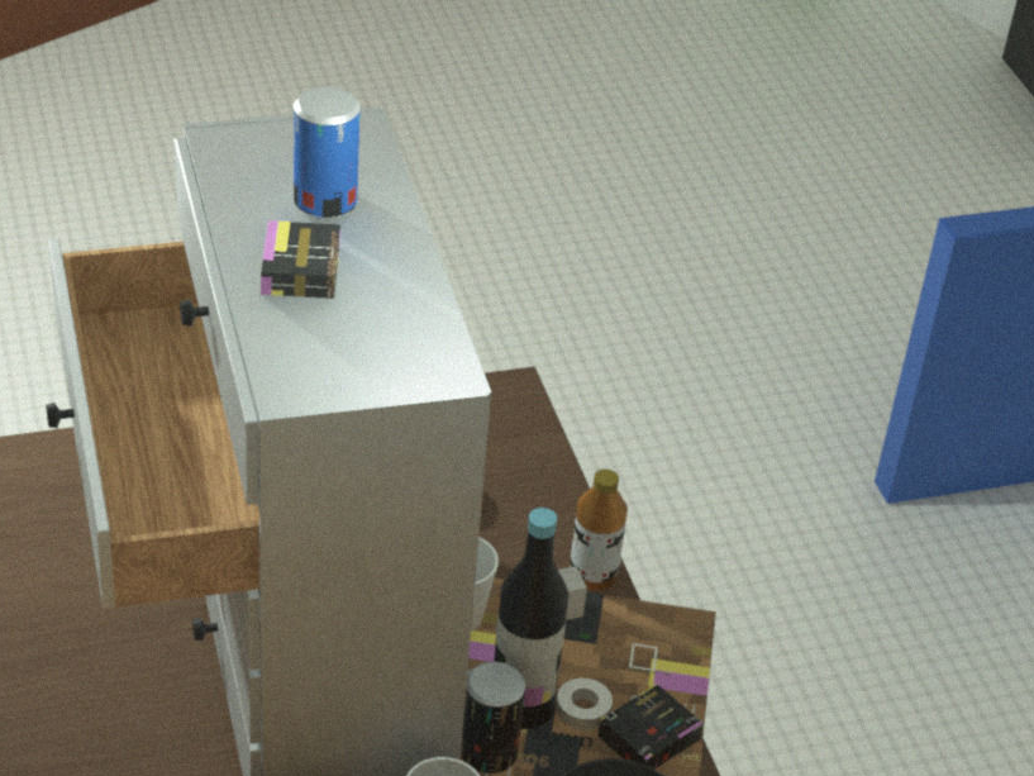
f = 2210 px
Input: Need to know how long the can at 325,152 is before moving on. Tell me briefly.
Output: Somewhere around 0.4 feet.
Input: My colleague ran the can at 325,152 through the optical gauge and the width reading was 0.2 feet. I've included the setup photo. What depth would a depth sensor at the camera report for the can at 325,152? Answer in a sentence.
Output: That's 6.8 feet.
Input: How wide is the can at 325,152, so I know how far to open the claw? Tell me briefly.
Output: 0.2 feet
